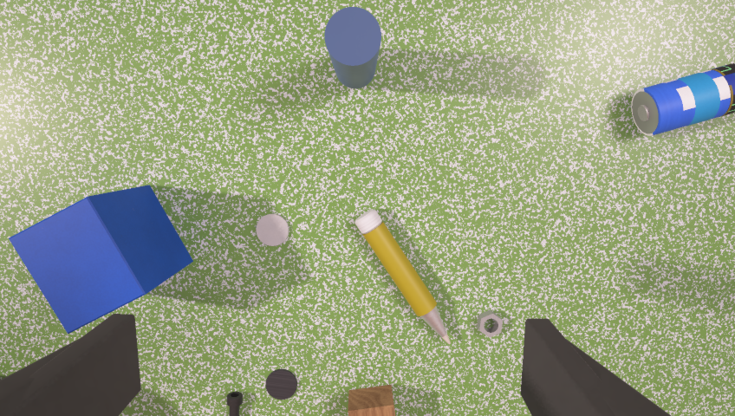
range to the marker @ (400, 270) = 0.271 meters
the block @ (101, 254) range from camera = 0.217 meters
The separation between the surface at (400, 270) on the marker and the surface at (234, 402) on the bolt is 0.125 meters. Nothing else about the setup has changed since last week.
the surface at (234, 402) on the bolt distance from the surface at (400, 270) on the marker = 0.125 meters
